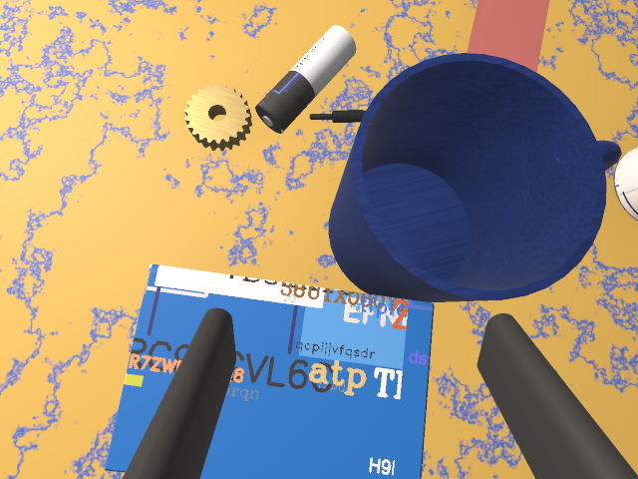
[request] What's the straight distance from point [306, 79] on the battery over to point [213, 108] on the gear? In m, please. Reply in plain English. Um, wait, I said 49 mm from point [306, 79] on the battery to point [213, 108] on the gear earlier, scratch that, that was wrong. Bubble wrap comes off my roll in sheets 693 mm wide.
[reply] From point [306, 79] on the battery to point [213, 108] on the gear it is 0.057 metres.
